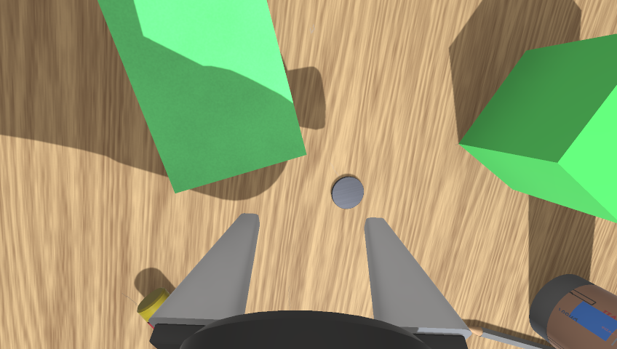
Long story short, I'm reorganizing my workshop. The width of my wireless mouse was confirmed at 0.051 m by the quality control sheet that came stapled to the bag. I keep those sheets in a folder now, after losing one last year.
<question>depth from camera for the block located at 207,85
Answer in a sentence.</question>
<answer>The distance from the camera to the block located at 207,85 is 0.108 m.</answer>
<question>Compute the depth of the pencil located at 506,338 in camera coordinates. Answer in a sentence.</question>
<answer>The camera depth at the pencil located at 506,338 is 0.233 m.</answer>
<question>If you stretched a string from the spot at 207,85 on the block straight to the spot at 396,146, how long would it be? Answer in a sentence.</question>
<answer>The segment joining the spot at 207,85 on the block and the spot at 396,146 has a length of 0.119 m.</answer>
